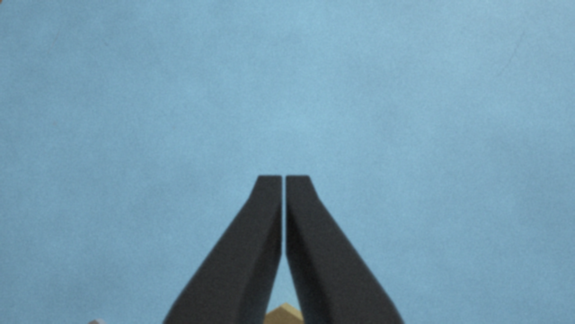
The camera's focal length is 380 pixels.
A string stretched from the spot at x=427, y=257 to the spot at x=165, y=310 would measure 129 mm.
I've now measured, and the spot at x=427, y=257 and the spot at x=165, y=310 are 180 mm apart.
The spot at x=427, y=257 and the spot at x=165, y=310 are 180 mm apart.
